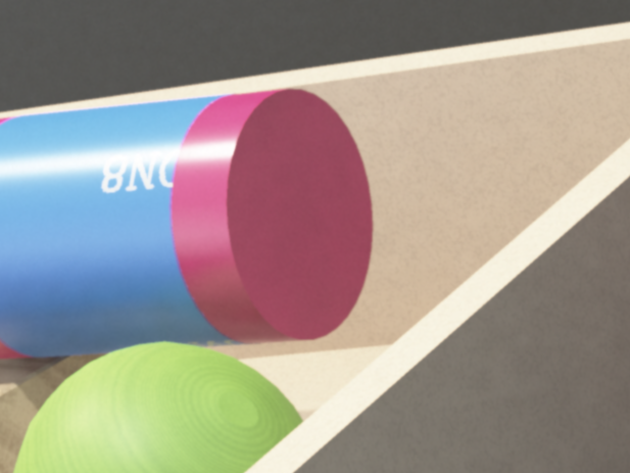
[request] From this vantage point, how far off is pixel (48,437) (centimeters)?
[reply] Approx. 94.5 centimeters.
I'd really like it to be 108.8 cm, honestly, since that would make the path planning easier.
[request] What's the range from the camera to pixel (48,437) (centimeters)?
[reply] Approx. 94.5 centimeters.
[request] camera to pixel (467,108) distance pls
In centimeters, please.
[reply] Approx. 108.1 centimeters.
